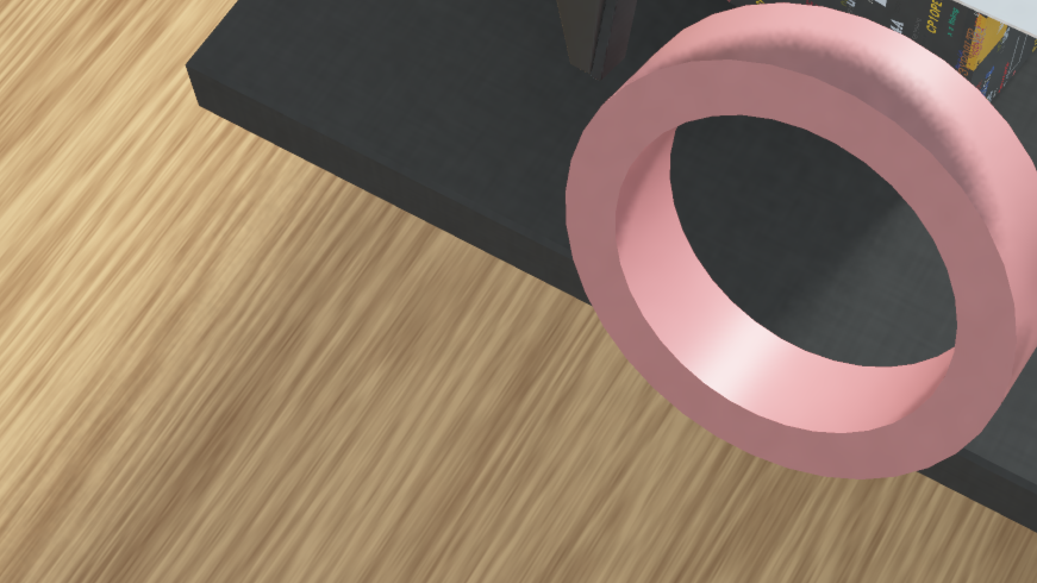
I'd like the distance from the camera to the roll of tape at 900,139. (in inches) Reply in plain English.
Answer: Measured from the camera, the roll of tape at 900,139 is 15 in away.
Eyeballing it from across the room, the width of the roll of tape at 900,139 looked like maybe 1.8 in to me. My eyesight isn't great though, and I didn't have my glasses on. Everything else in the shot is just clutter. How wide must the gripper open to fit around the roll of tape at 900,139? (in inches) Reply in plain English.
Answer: The width of the roll of tape at 900,139 is 3.8 in.
